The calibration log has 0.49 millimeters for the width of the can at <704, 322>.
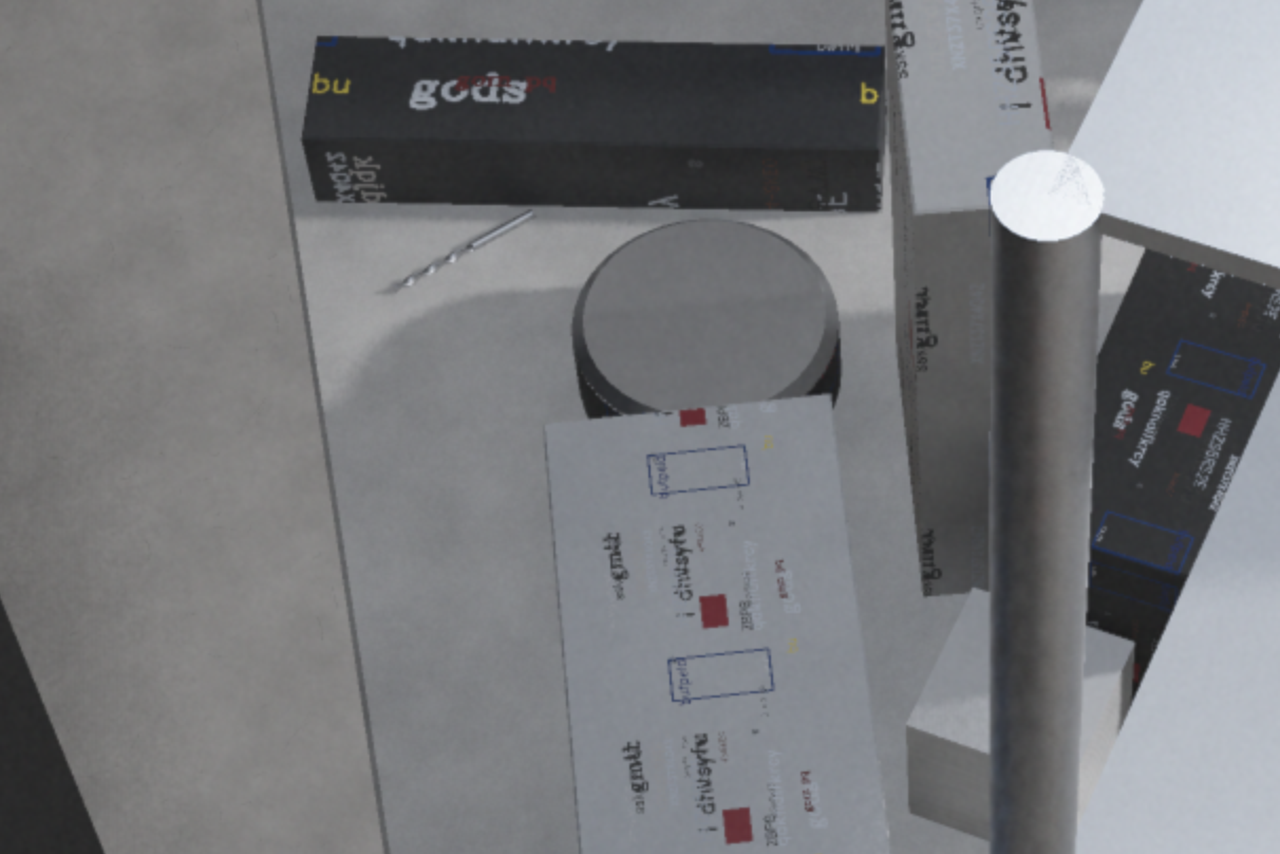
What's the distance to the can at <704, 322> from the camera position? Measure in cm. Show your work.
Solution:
0.49 millimeters can't be right, so I'll go by the picture.
Real size ≈ 8.4 cm
Edge pixels: (574, 321), (838, 311)
Apparent size = √((838 - 574)² + (321 - 311)²) = 264 px
Focal length ≈ 3810 px
Distance from the camera = focal length · real size / apparent size = 3810 · 8.4 / 264 = 121.2 cm
